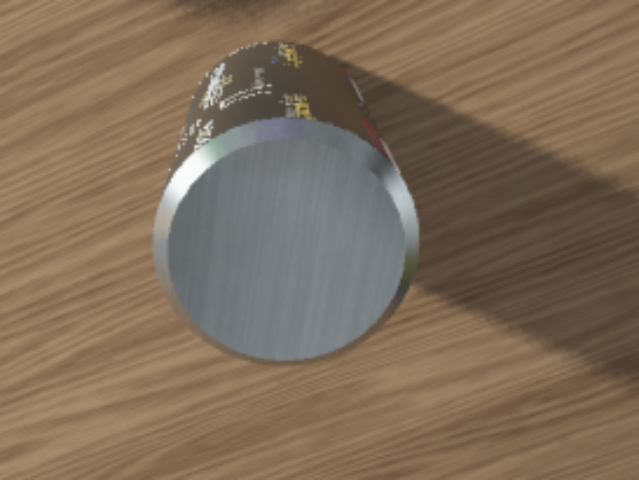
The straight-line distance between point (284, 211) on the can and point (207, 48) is 0.126 m.
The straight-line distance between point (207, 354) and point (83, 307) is 0.054 m.
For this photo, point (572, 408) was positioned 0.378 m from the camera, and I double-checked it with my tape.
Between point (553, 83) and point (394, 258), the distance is 0.143 m.
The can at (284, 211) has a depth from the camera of 0.208 m.
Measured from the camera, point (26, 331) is 0.349 m away.
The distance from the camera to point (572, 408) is 0.378 m.
